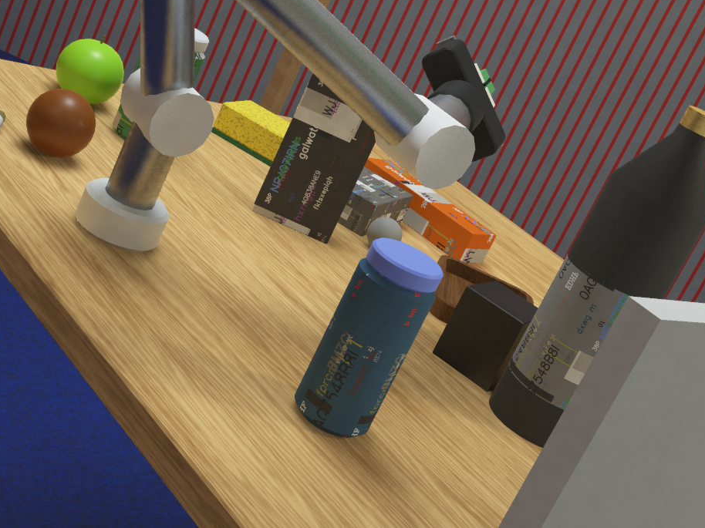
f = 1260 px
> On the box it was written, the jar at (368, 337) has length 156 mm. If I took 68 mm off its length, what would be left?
88 mm.
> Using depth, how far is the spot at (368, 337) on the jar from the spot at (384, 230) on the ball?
470 mm.
